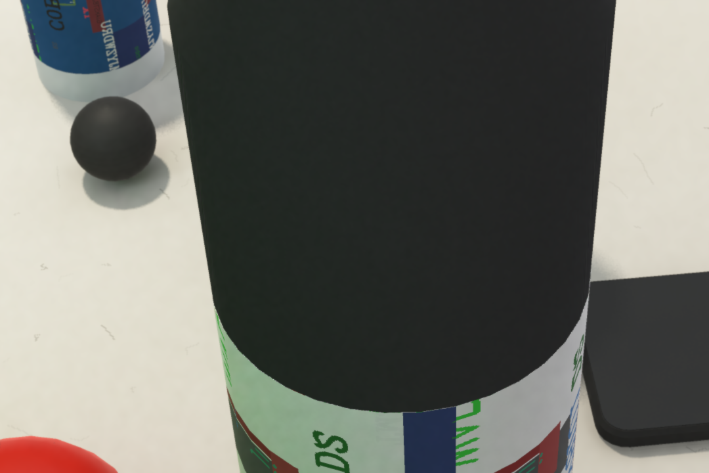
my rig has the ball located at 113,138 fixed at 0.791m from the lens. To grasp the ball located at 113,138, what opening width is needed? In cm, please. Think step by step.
Distance ≈ 79.1 cm (as stated)
Opposite edges: (70, 138), (155, 138)
Apparent size = 155 - 70 = 85 px
Focal length ≈ 1540 px
Physical size = distance * apparent size / focal length = 79.1 * 85 / 1540 = 4.4 cm
